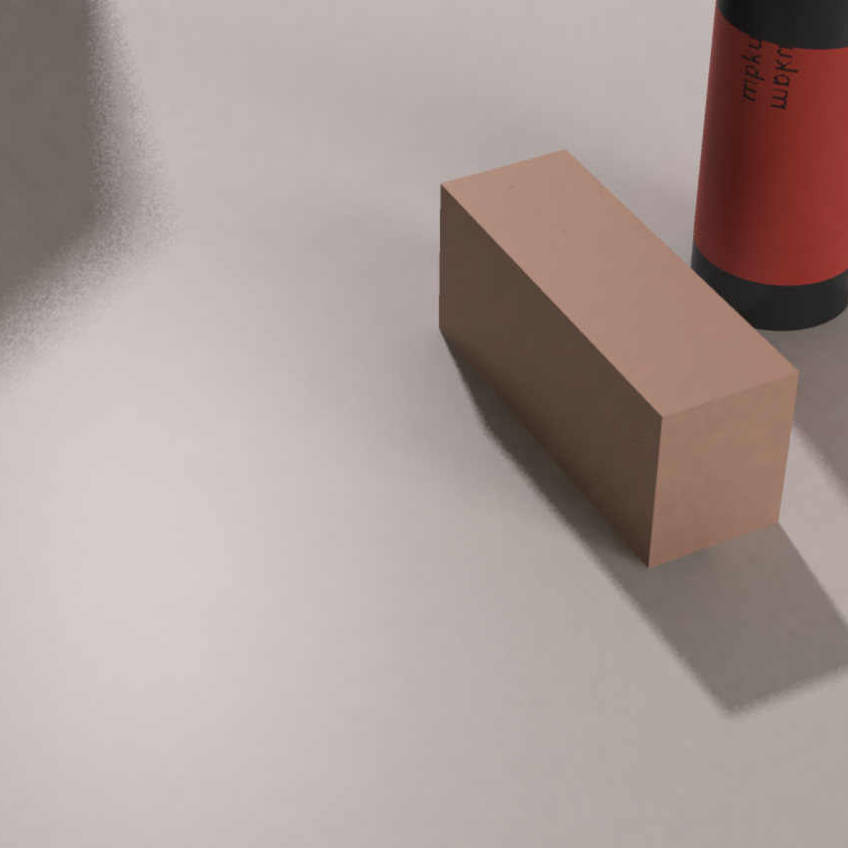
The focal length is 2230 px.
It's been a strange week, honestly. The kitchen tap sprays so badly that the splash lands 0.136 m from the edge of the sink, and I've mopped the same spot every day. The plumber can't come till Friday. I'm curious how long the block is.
0.118 m
